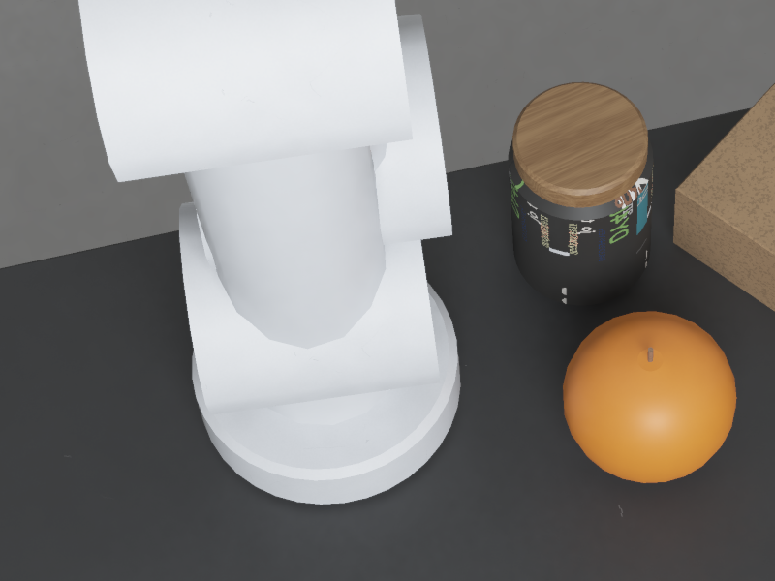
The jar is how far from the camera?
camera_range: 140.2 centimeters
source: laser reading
140.2 centimeters
